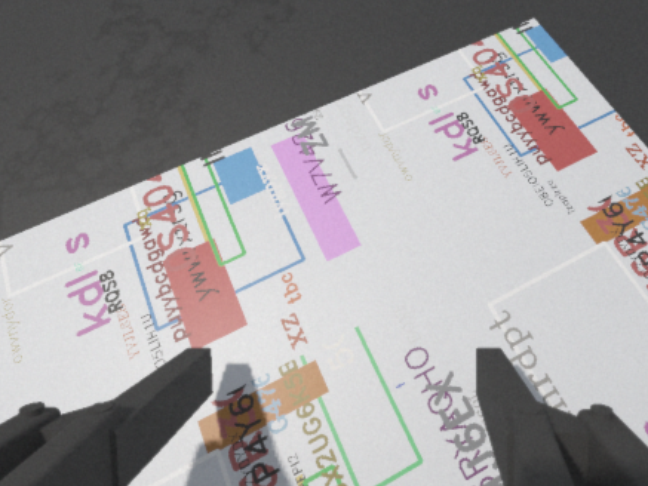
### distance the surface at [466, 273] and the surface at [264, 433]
Just about 87 mm.

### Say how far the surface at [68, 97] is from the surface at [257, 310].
Straight line: 135 mm.

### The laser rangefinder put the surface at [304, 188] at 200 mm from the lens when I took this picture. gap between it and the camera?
Based on your figure, 200 mm.

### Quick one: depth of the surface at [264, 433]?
Depth: 169 mm.

